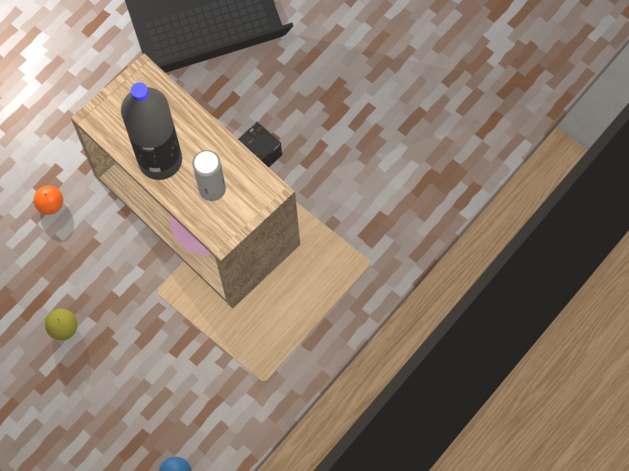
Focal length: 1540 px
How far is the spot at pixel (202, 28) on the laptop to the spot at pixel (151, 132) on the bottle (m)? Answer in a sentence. From the spot at pixel (202, 28) on the laptop to the spot at pixel (151, 132) on the bottle it is 0.71 m.
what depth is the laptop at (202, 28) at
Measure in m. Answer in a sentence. Seen from the camera, the laptop at (202, 28) lies at a depth of 3.46 m.
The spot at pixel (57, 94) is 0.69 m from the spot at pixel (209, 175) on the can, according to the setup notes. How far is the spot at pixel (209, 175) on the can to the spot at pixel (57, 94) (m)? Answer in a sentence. The 3D distance between the spot at pixel (209, 175) on the can and the spot at pixel (57, 94) comes to 0.69 m.
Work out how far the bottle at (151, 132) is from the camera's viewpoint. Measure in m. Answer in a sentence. The z-distance from the camera to the bottle at (151, 132) is 2.79 m.
